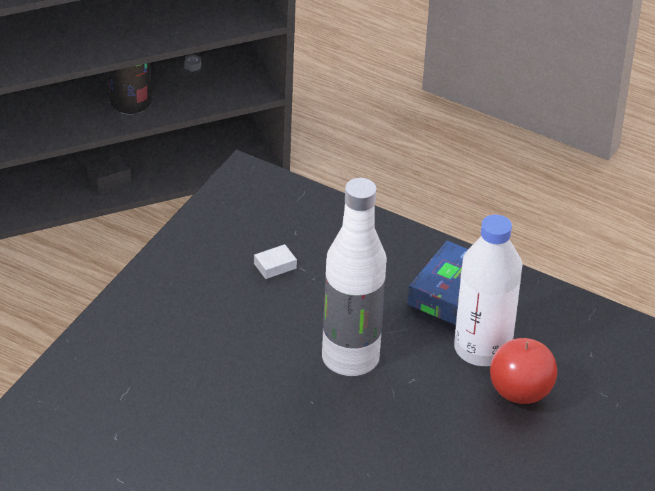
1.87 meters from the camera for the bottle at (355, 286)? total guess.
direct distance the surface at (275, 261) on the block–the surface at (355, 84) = 1.58 meters
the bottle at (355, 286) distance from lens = 2.38 meters
